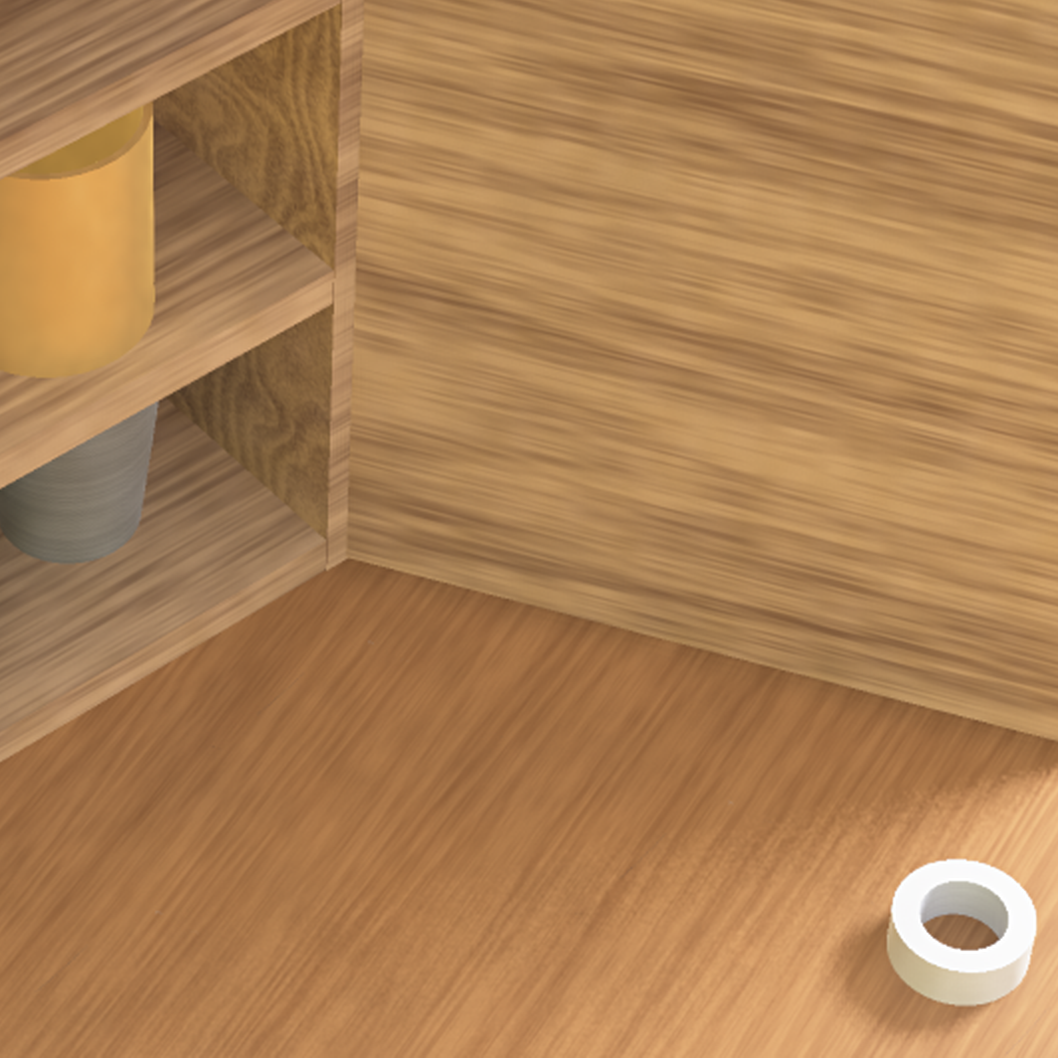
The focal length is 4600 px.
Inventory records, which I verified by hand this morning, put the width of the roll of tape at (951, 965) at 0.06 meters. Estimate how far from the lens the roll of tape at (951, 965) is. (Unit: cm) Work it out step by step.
Real size ~ 6.0 cm, as given
Edges: (892, 919), (1030, 946)
Apparent size = sqrt((1030 - 892)**2 + (946 - 919)**2) = 141 px
Distance = focal length * real size / apparent size = 4600 * 6.0 / 141 = 195.7 cm
